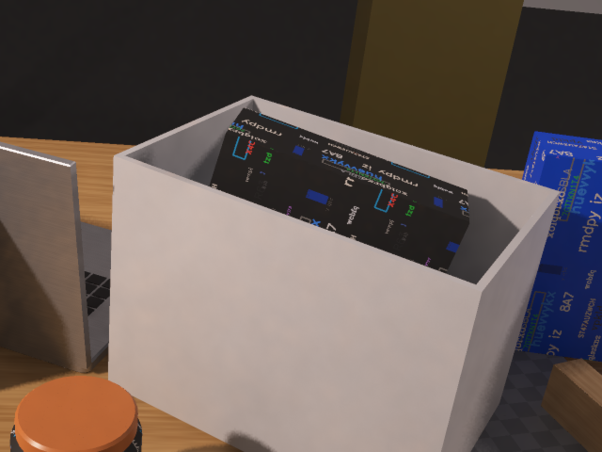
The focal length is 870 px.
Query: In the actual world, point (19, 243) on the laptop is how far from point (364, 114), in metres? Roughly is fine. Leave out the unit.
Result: 1.61
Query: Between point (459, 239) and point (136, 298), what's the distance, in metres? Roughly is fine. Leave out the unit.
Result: 0.27
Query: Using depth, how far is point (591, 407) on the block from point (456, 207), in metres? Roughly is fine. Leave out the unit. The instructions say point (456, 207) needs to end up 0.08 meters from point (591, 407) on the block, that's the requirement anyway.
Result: 0.23
